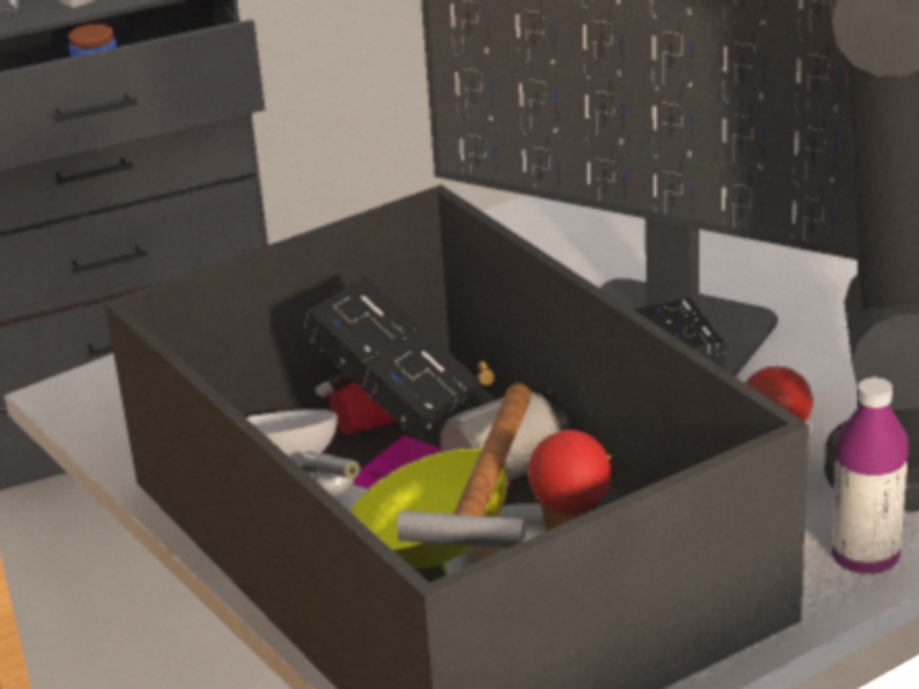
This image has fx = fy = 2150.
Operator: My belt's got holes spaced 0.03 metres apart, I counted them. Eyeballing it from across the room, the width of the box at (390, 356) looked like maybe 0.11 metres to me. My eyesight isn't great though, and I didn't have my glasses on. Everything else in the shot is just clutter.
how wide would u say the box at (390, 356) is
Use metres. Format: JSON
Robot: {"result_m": 0.09}
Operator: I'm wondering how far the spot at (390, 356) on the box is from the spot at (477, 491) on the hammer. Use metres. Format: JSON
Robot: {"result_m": 0.29}
